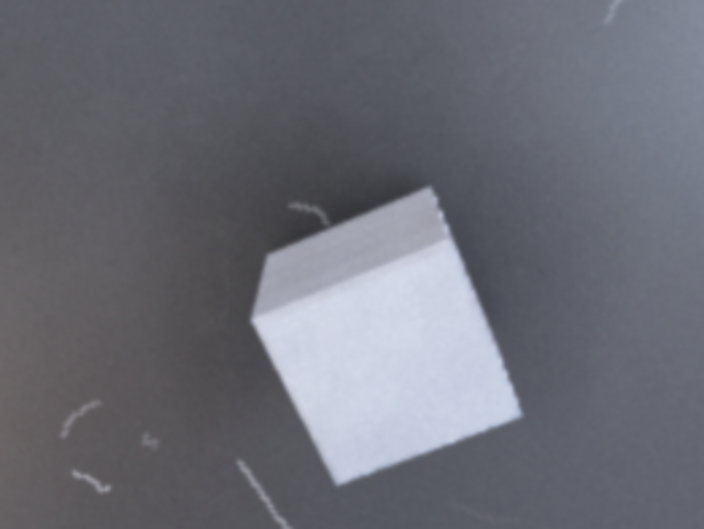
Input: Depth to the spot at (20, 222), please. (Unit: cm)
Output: about 13.7 cm
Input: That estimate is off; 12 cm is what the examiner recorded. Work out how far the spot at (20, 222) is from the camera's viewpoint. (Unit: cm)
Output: 12 cm
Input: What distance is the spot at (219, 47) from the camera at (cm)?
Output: about 11.3 cm
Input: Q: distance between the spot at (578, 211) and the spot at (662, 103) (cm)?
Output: about 1.7 cm
